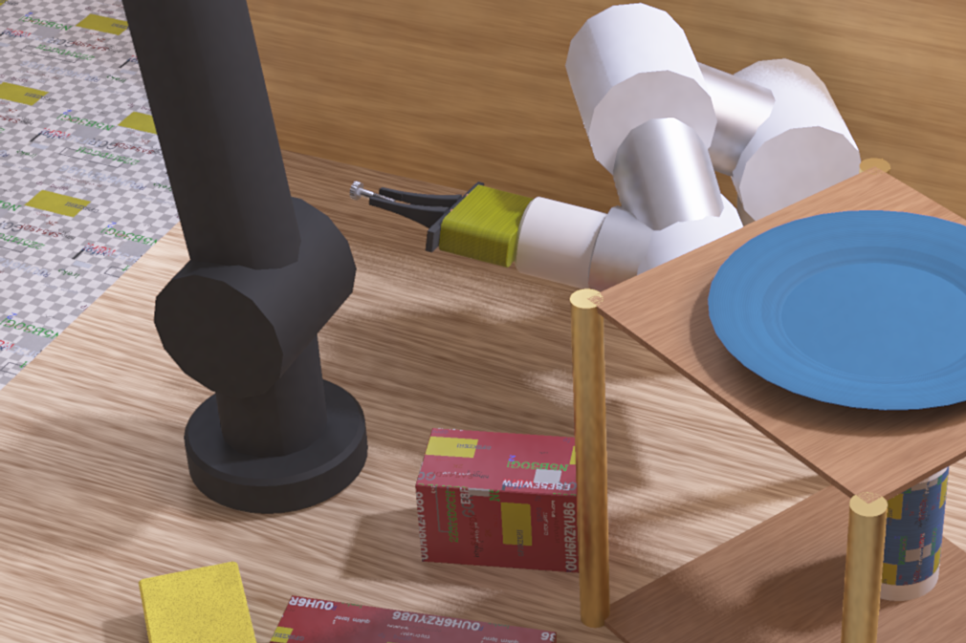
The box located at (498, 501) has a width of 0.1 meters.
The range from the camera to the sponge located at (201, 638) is 1.4 meters.
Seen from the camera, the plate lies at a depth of 1.2 meters.
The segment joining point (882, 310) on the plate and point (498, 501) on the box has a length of 0.3 meters.
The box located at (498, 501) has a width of 0.1 meters.
